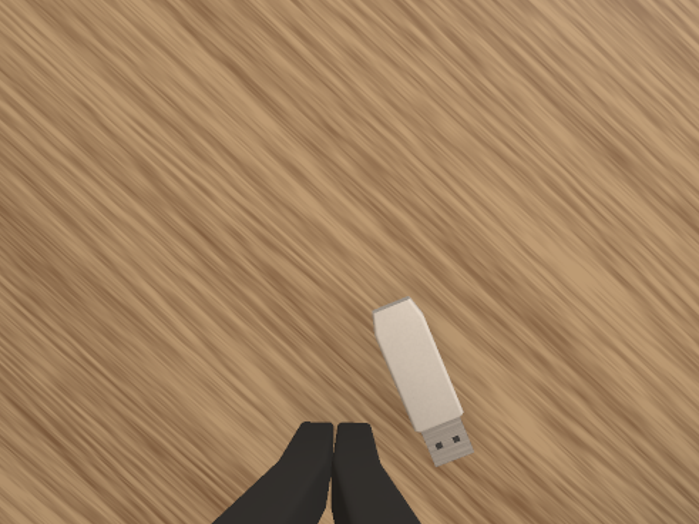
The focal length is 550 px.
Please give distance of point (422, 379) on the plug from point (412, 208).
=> They're about 0.049 meters apart.
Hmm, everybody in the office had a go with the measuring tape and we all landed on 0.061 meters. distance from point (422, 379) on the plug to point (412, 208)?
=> I get 0.061 meters.
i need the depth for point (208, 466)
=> The depth is 0.213 meters.
